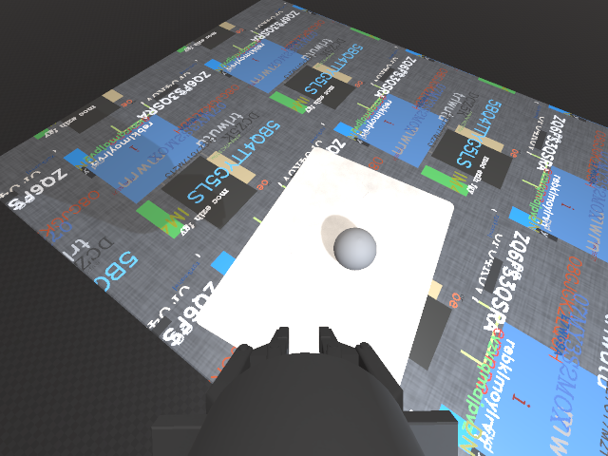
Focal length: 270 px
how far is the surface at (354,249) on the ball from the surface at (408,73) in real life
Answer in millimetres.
Roughly 482 millimetres.
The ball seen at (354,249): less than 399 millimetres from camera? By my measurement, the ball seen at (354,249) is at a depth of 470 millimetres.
No.
